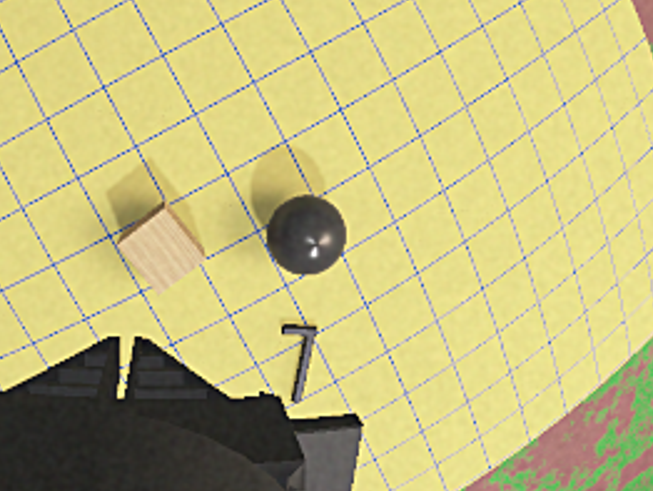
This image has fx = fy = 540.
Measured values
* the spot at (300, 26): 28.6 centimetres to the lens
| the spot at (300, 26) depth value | 28.6 centimetres |
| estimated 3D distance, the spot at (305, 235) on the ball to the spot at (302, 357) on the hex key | 9.1 centimetres |
